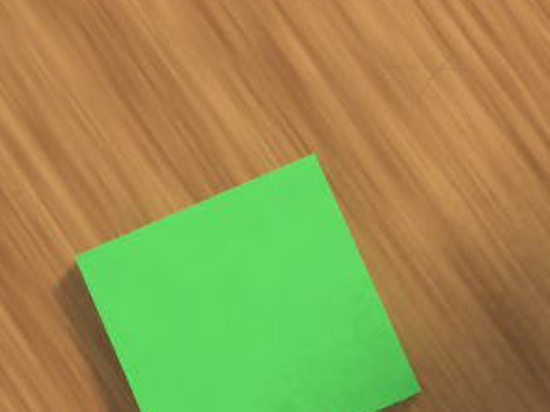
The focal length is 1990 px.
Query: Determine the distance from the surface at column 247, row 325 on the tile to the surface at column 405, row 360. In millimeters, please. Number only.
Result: 38
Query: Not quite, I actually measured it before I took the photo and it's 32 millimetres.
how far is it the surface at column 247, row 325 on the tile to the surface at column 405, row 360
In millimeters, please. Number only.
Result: 32
